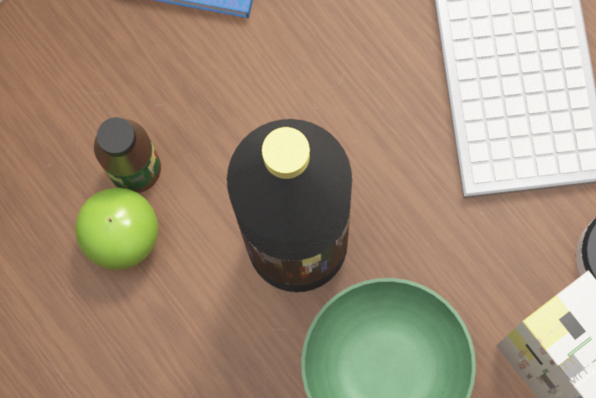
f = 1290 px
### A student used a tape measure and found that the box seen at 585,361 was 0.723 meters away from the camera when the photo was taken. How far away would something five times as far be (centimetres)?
361.5 cm

